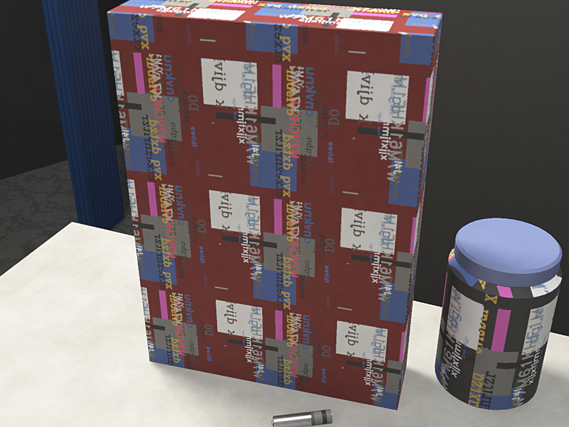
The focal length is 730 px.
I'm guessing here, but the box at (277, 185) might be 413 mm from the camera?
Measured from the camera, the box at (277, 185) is 492 mm away.
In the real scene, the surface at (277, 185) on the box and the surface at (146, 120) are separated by 100 mm, point to point.
